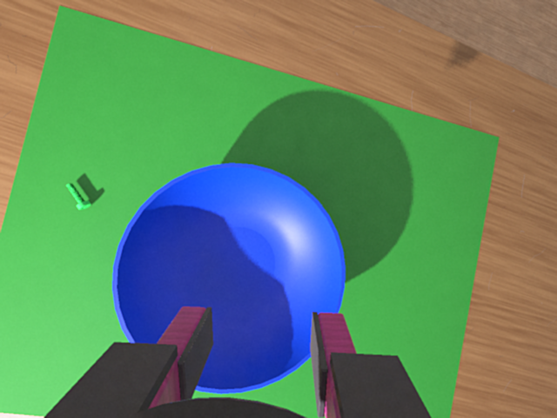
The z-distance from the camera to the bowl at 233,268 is 0.231 meters.
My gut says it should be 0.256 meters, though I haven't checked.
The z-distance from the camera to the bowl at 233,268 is 0.231 meters.
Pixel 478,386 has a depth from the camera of 0.273 meters.
